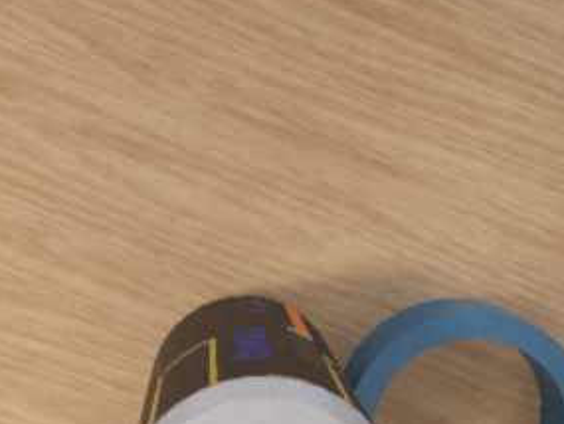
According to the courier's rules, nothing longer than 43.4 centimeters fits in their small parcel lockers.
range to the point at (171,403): 19 centimeters
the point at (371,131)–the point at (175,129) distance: 7.7 centimeters
